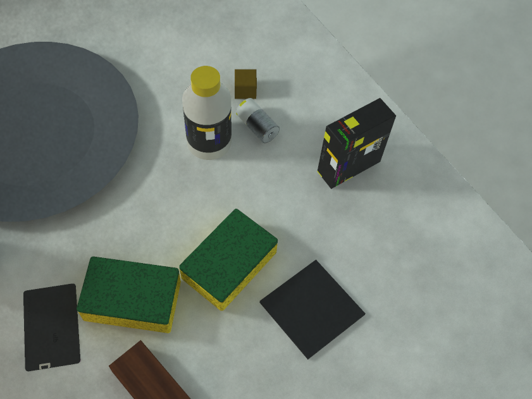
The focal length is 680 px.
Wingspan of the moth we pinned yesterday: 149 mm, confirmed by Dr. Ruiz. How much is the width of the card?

55 mm

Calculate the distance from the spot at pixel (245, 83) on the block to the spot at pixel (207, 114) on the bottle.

111 mm

